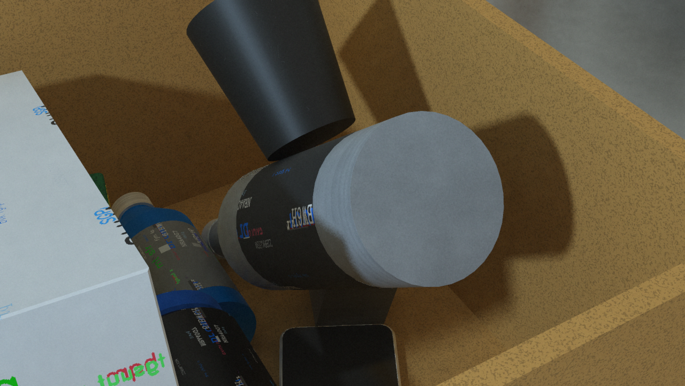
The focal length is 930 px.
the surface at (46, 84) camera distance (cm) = 60.3
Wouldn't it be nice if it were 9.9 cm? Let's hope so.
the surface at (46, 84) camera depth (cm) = 60.3
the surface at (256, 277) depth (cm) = 53.1
